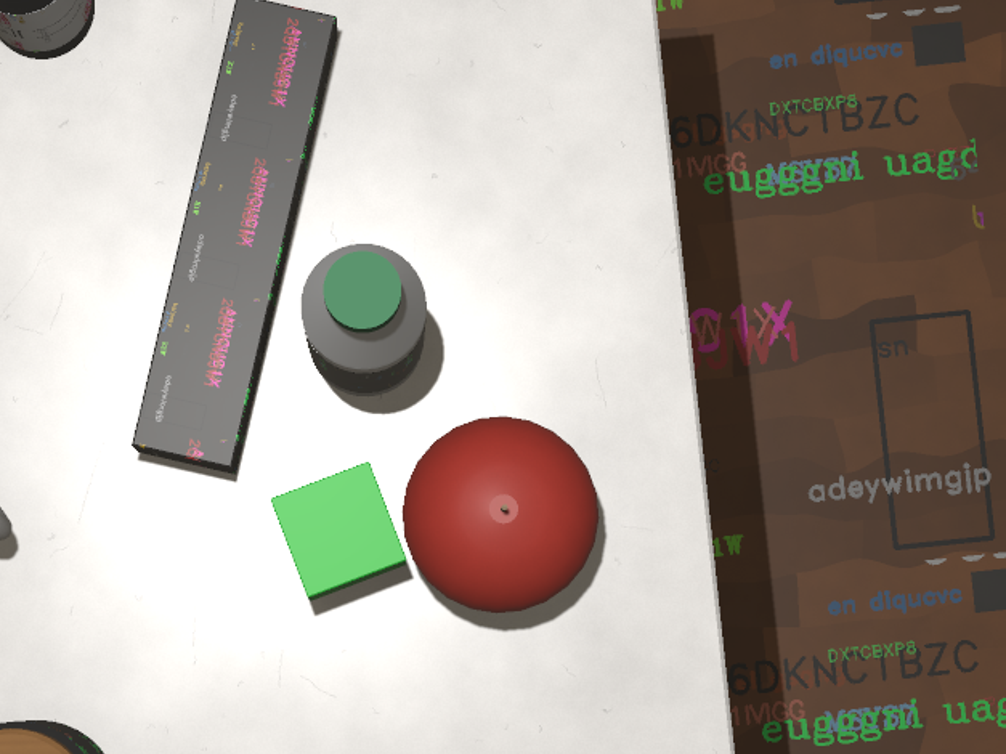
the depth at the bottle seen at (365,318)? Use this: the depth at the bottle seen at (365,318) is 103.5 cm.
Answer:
103.5 cm.
